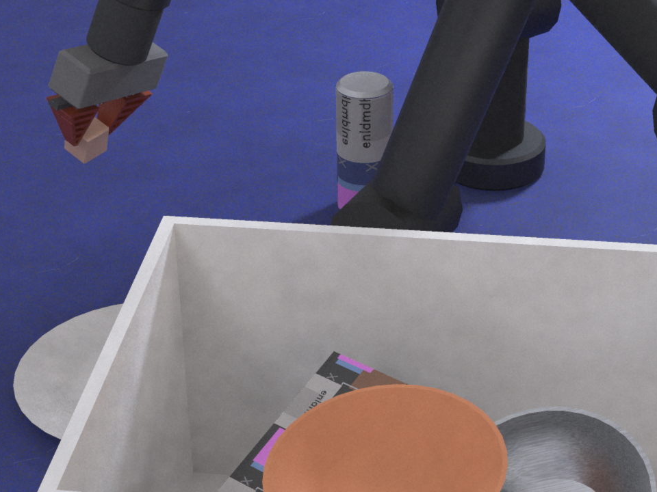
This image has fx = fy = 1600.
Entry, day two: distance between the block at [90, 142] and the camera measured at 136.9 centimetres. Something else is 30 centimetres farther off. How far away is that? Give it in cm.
That would be 166.9 centimetres.

